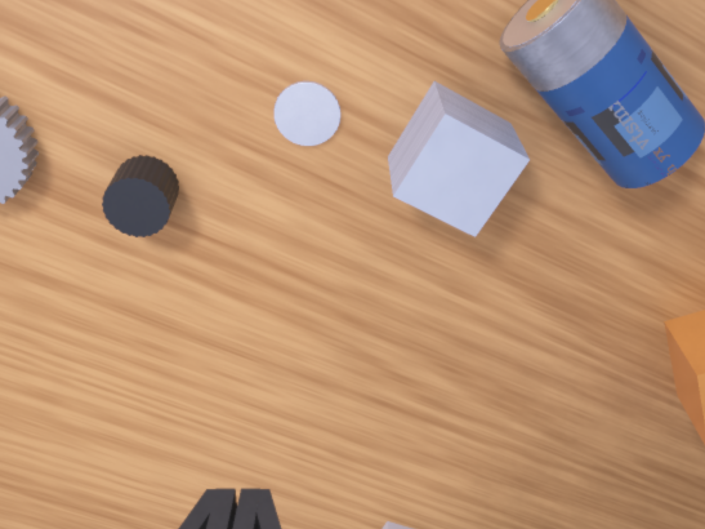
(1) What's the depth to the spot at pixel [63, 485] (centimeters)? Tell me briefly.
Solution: About 34.5 cm from the camera.
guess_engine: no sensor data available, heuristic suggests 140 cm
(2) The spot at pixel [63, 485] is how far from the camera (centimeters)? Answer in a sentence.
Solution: Its depth is about 34.5 cm.
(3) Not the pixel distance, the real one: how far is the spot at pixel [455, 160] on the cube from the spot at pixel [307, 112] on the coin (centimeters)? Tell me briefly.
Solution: About 5.3 cm, straight-line.
